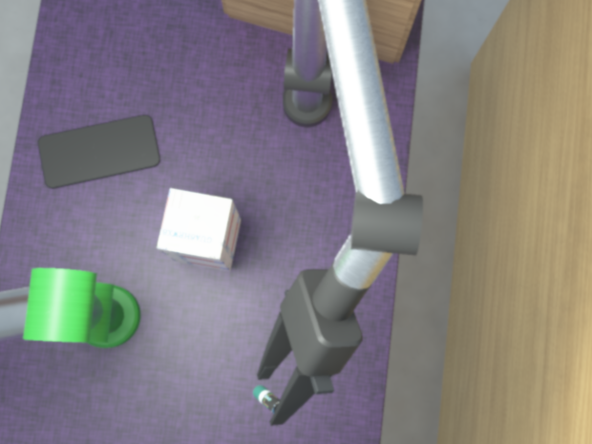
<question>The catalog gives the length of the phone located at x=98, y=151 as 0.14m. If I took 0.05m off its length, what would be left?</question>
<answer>0.09m</answer>
